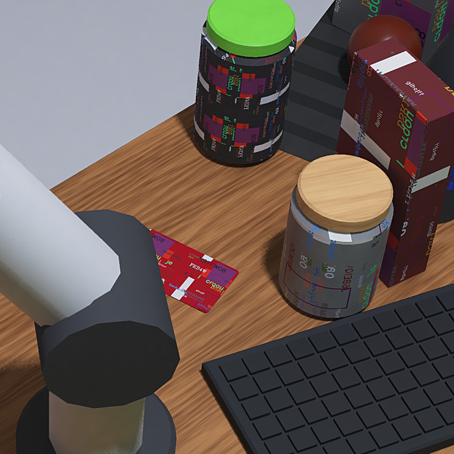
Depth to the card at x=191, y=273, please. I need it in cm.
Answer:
The range from the camera to the card at x=191, y=273 is 125cm.
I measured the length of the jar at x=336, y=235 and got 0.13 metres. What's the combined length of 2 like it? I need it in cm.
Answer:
It works out to 26cm.
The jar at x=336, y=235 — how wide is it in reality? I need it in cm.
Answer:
The span of the jar at x=336, y=235 from edge to edge is 7.7cm.
